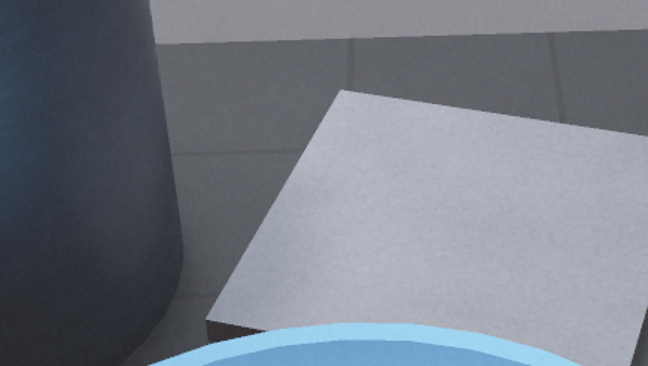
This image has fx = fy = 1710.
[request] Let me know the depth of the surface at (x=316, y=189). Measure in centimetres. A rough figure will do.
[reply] around 25 centimetres
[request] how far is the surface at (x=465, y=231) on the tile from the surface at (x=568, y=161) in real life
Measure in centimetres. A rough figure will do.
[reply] around 2 centimetres
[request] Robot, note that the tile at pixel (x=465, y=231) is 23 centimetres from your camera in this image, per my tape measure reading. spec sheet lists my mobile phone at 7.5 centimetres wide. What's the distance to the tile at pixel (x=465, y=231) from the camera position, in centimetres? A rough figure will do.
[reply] 23 centimetres
